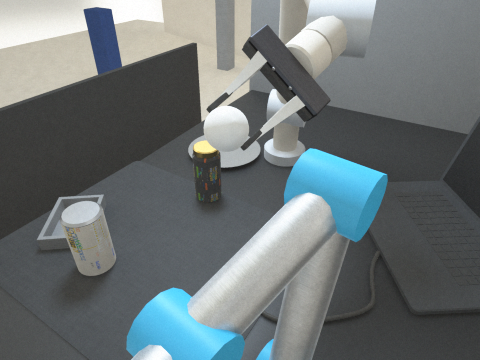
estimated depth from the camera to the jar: 72.6 cm
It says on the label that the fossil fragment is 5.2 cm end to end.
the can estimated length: 13.2 cm
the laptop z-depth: 68.1 cm
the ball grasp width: 5.5 cm
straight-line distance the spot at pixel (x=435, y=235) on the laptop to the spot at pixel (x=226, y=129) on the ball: 51.8 cm
